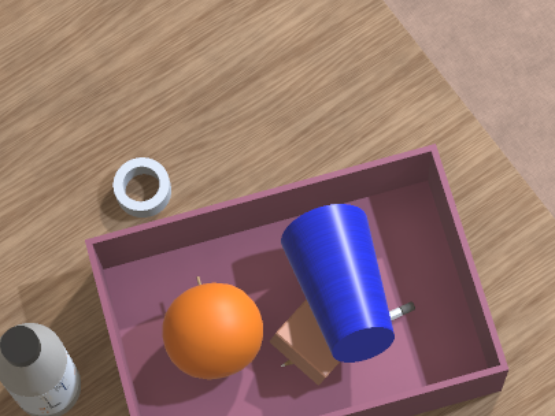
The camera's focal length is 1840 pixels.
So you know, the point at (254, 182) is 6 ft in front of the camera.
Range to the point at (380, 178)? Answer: Roughly 5.8 ft
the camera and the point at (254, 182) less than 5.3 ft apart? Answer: No
